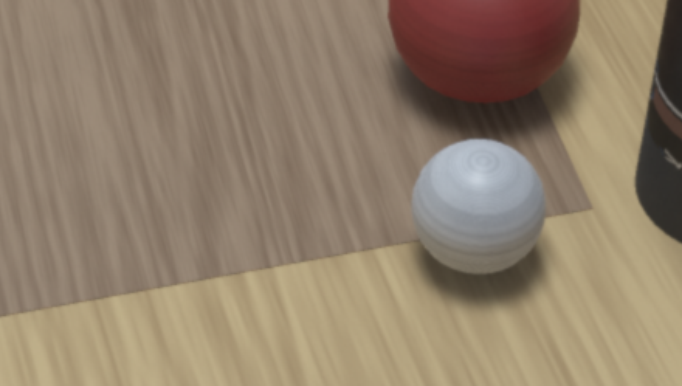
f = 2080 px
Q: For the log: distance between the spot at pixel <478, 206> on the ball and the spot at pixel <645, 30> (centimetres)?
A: My estimate is 18.3 cm.
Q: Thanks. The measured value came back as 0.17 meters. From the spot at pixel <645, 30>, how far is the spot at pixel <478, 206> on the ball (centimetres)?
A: It comes to 17 cm.
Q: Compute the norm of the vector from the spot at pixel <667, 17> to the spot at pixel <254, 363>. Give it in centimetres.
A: It comes to 19.6 cm.
